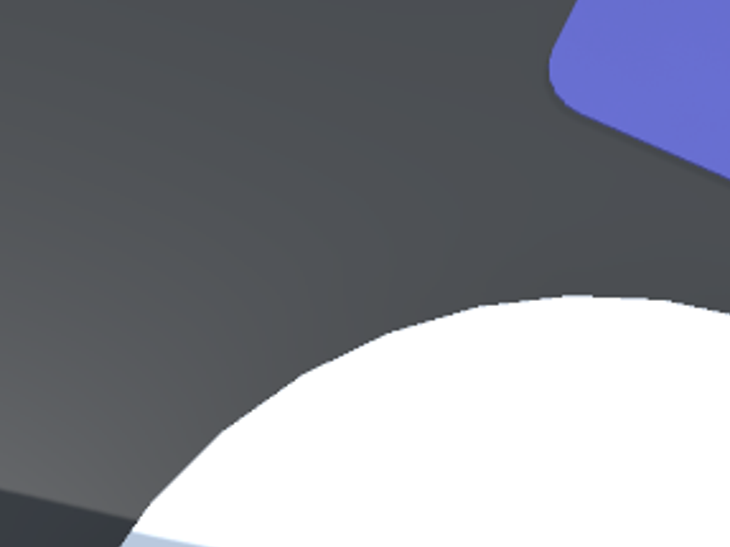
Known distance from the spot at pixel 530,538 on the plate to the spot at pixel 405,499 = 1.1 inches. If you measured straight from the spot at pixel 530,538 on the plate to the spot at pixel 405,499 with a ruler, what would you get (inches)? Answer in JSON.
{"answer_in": 1.1}
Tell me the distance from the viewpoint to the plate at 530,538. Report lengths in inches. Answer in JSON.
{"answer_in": 14}
